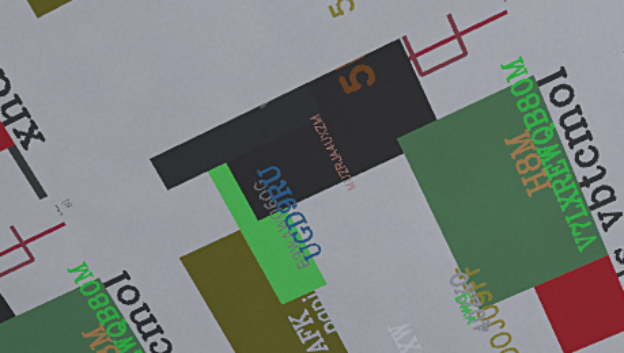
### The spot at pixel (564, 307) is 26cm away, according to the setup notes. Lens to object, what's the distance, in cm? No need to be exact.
Based on your figure, 26cm.

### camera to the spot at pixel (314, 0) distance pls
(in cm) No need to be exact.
22cm.

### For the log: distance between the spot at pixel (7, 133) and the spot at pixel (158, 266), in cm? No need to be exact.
I get 5cm.

